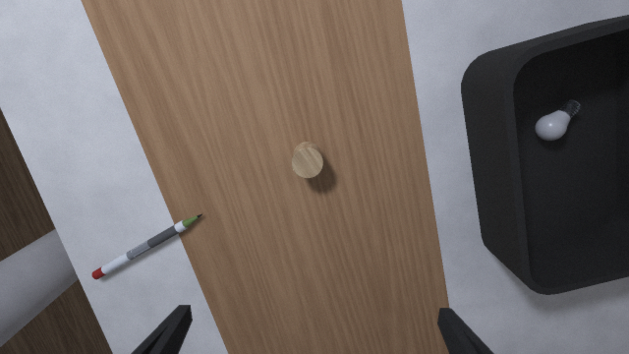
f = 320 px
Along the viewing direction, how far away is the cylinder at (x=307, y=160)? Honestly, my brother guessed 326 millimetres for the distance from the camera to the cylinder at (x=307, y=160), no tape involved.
approx. 264 millimetres

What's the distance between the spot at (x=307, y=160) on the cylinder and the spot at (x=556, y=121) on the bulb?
approx. 207 millimetres

